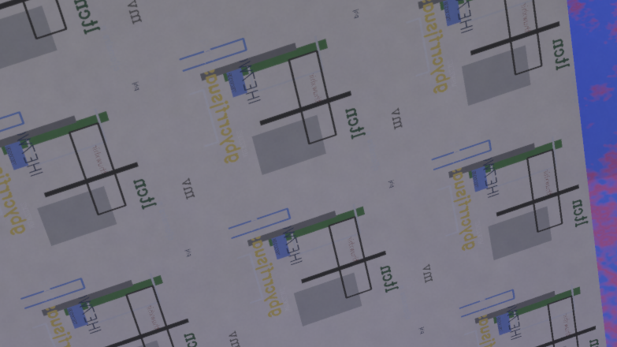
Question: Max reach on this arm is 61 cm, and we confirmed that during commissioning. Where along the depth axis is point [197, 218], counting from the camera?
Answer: 45 cm

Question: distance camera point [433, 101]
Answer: 45 cm

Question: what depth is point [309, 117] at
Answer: 44 cm

